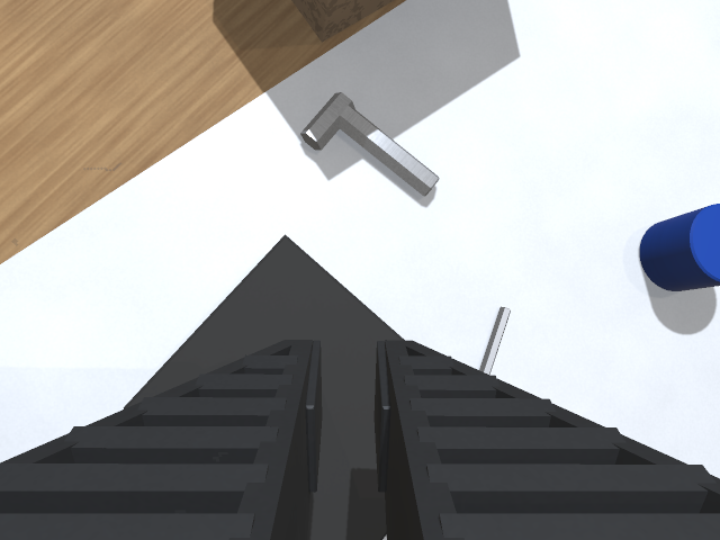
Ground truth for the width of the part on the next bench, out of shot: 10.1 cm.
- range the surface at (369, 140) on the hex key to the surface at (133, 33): 7.6 cm.
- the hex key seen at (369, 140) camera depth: 15.5 cm.
